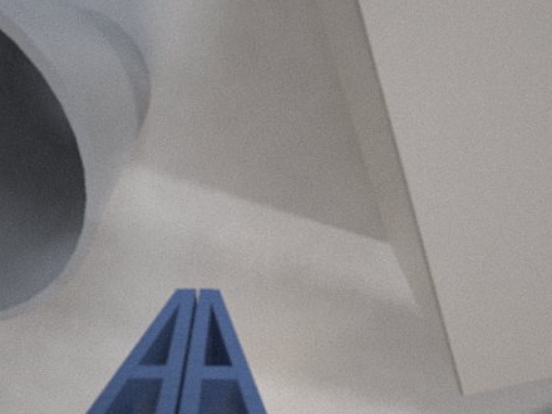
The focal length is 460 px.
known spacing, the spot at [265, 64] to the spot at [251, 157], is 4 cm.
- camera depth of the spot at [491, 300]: 12.5 cm.
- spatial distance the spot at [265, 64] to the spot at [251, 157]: 4 cm.
